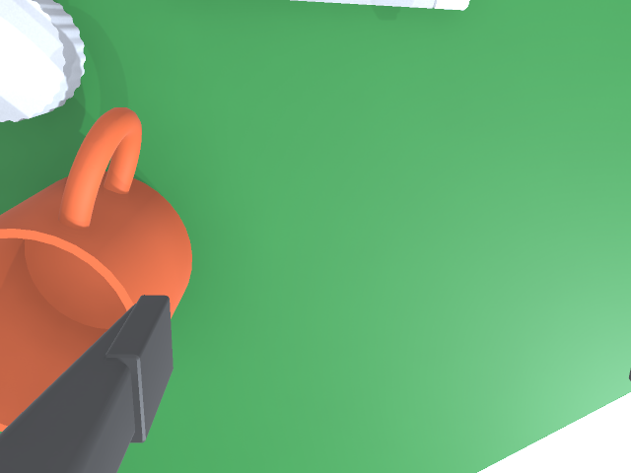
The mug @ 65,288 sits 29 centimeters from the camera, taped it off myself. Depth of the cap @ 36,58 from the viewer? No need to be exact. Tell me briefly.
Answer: The camera is 24 centimeters from the cap @ 36,58.
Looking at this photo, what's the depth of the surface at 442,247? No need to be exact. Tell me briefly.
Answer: Depth: 29 centimeters.
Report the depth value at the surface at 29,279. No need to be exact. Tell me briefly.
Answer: 29 centimeters.
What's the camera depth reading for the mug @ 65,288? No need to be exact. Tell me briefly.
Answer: It's 29 centimeters away.
